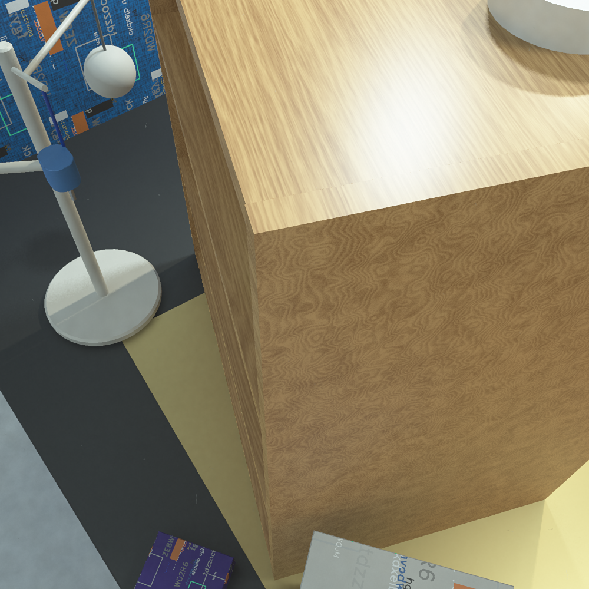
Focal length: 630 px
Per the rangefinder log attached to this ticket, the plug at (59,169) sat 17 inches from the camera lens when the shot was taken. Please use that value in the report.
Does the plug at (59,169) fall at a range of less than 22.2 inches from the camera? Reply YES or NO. YES
